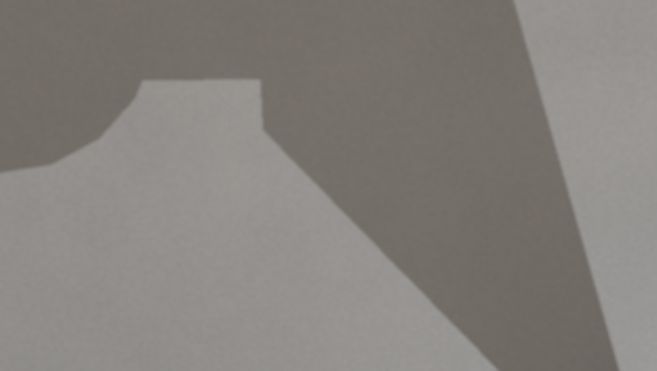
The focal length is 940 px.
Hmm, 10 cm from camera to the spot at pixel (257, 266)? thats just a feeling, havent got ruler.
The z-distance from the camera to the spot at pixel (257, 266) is 12 cm.
